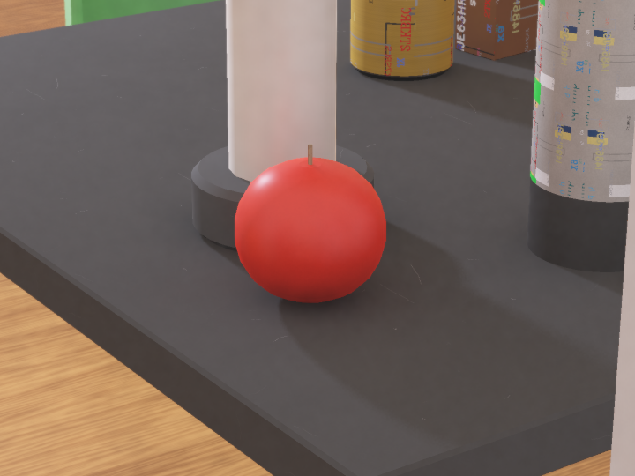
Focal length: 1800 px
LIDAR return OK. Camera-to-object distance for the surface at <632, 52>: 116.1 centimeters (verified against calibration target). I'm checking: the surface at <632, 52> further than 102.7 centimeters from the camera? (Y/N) Y
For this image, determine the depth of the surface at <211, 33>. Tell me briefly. The surface at <211, 33> has a depth from the camera of 177.2 centimeters.
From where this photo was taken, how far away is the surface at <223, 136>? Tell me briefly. The distance from the camera to the surface at <223, 136> is 148.1 centimeters.
